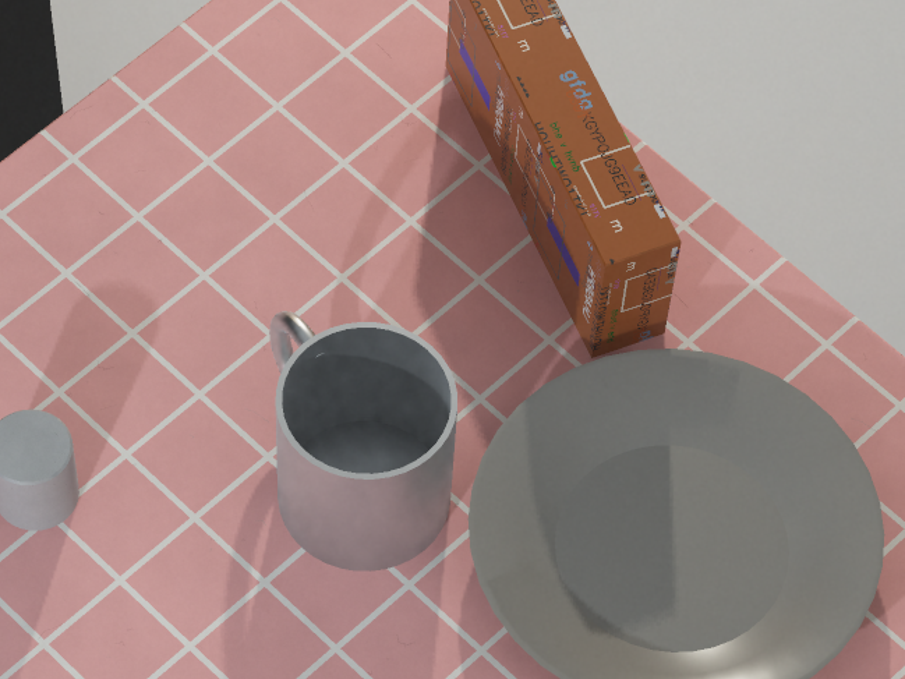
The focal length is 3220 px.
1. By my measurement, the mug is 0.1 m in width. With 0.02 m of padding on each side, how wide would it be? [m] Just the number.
0.14
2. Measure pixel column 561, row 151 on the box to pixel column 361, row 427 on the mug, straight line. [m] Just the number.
0.2
